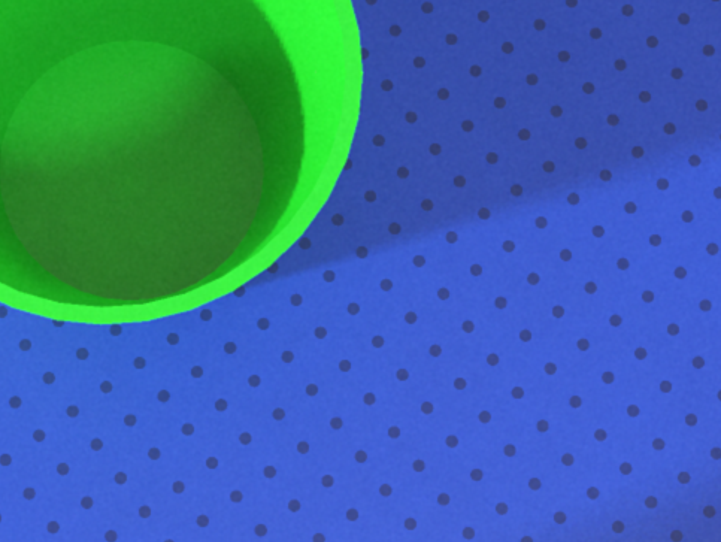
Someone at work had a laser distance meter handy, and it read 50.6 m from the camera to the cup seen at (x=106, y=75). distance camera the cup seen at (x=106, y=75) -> It looks closer to 50.6 cm, so I'd double-check that 50.6 m.
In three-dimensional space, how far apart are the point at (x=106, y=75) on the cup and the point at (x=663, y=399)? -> ~13.9 cm
